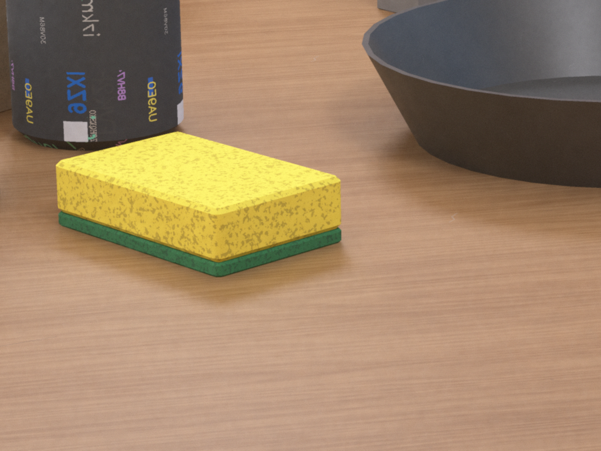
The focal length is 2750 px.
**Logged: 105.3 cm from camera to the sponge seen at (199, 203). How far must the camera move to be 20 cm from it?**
85.3 cm

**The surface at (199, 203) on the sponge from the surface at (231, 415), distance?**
15.9 cm

